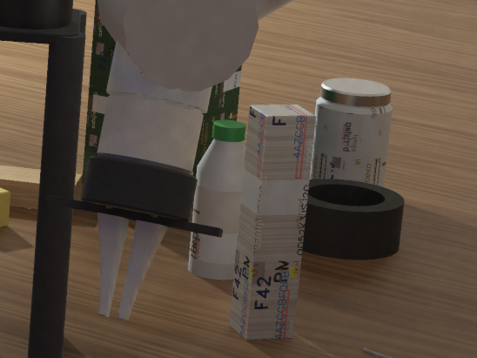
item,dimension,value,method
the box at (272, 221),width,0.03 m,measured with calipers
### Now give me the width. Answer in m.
0.03 m

